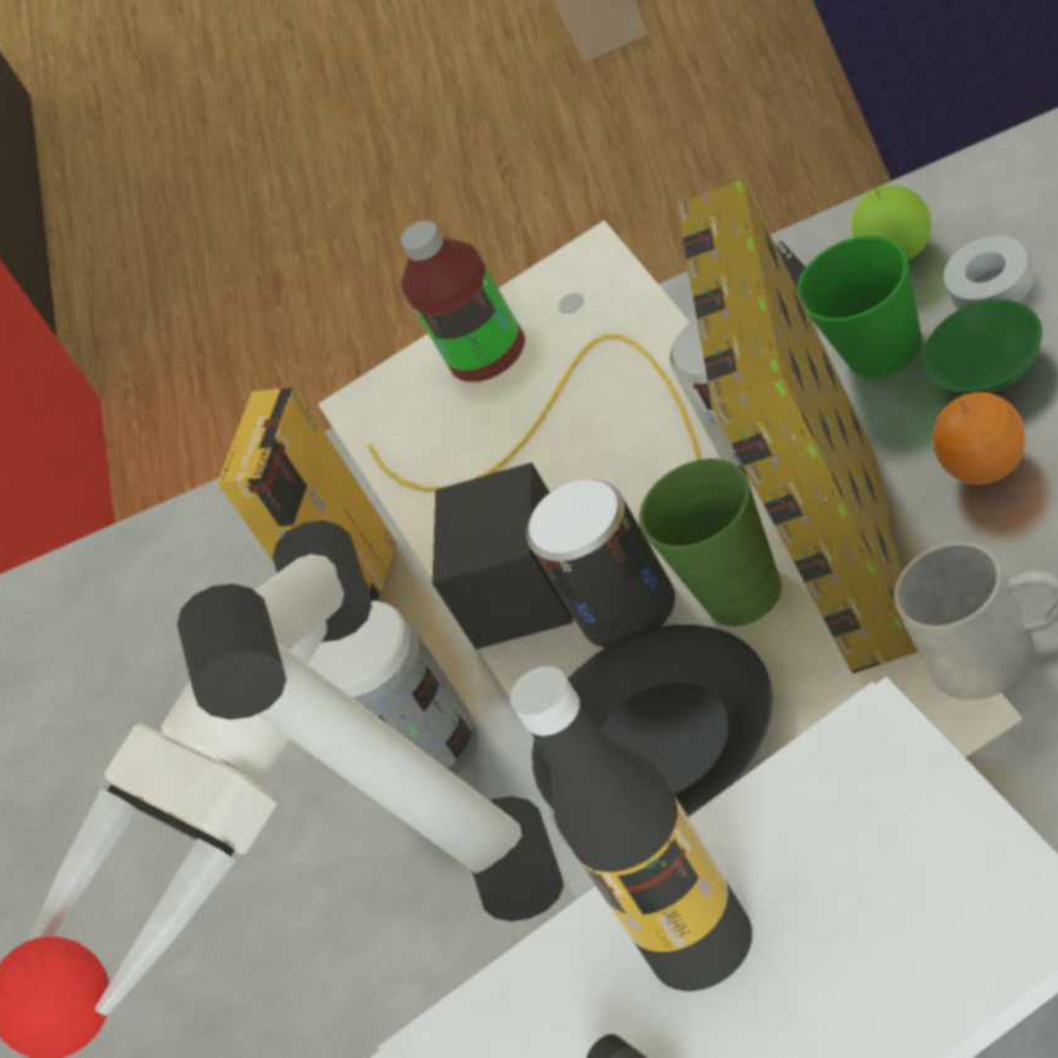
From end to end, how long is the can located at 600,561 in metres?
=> 0.12 meters
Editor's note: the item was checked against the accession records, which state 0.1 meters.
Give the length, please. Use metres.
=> 0.1 meters
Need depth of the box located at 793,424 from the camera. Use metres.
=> 1.75 meters
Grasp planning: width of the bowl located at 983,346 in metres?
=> 0.08 meters
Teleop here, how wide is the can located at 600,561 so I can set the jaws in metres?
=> 0.06 meters
